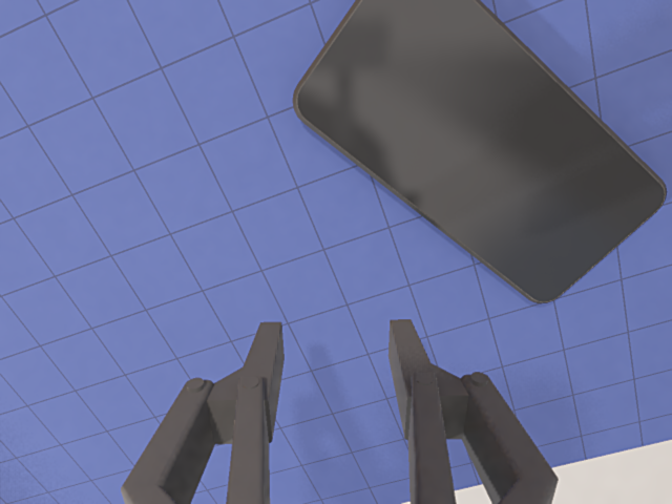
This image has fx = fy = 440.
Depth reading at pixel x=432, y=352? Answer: roughly 21.7cm
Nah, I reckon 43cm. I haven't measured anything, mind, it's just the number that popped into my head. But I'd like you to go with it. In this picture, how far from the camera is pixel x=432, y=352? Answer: roughly 21.7cm
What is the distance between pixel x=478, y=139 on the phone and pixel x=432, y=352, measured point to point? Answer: roughly 10.5cm
